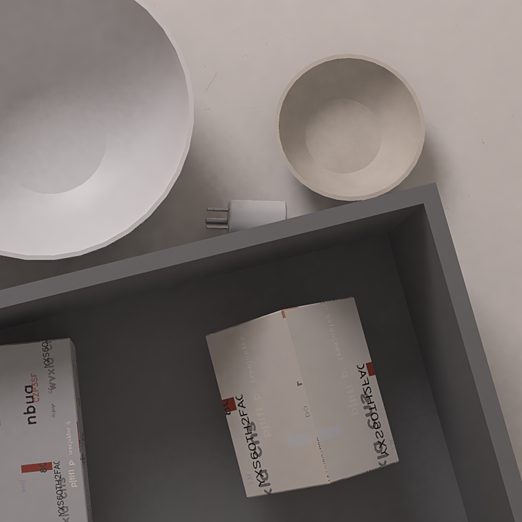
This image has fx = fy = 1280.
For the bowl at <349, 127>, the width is 10.5 cm.
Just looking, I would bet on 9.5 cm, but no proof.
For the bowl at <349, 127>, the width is 10.5 cm.
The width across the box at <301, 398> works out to 10.1 cm.
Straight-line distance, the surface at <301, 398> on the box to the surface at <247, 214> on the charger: 14.8 cm.
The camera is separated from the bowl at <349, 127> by 91.9 cm.
